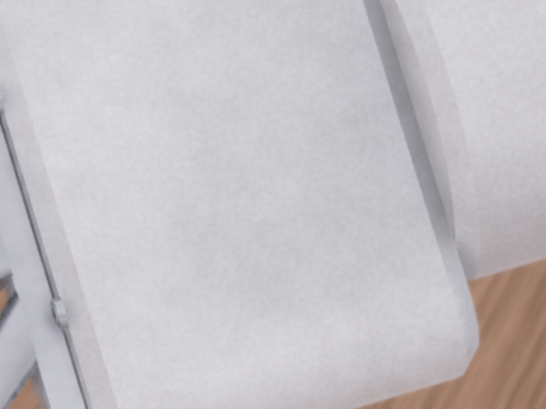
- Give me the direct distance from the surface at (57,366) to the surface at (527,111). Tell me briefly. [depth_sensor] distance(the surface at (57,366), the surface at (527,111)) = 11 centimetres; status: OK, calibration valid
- From what you told me, 11 centimetres.
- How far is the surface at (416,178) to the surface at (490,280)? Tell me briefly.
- 128 centimetres
